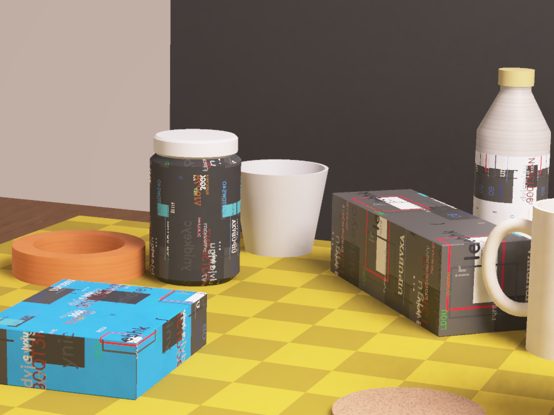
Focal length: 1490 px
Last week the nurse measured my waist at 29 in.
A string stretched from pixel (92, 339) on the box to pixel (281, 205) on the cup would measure 16 in.
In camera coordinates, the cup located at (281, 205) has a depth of 51 in.
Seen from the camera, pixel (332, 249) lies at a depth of 49 in.
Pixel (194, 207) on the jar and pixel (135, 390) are 11 in apart.
